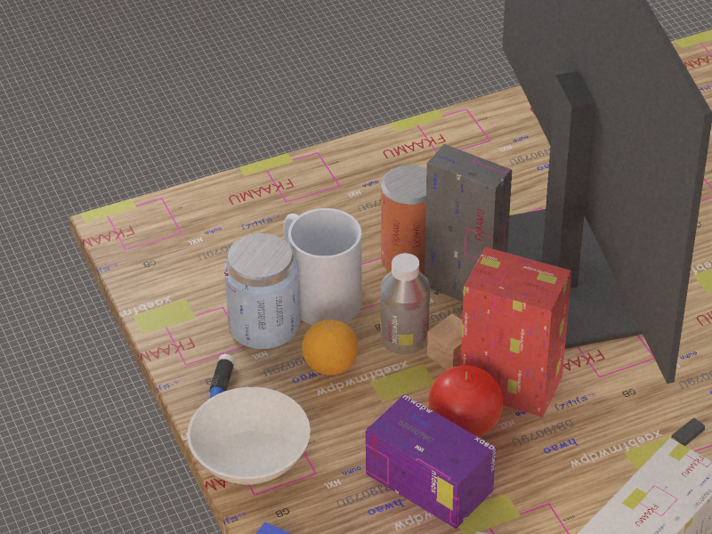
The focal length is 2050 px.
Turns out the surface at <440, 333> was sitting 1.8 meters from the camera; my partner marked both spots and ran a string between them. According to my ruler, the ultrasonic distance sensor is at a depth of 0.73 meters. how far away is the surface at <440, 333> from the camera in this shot 1.8 meters
